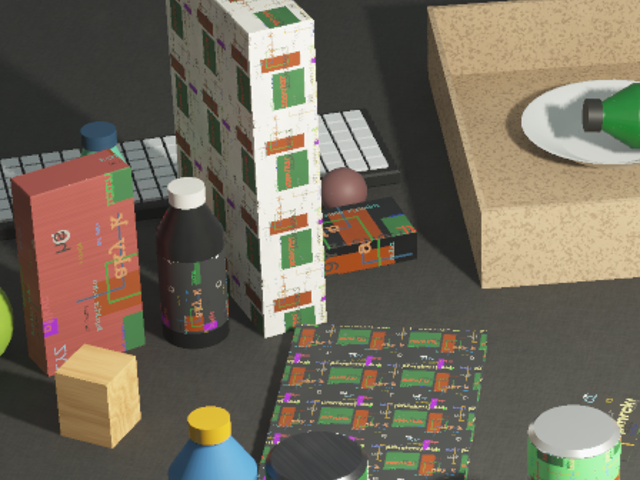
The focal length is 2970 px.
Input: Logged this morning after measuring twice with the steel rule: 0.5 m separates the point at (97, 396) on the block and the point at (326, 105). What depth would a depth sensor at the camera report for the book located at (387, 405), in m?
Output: The book located at (387, 405) has a depth from the camera of 2 m.
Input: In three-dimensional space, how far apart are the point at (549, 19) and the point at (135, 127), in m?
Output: Between the point at (549, 19) and the point at (135, 127), the distance is 0.3 m.
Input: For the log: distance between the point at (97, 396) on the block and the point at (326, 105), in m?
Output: Taking depth into account, the point at (97, 396) on the block and the point at (326, 105) are 0.5 m apart.
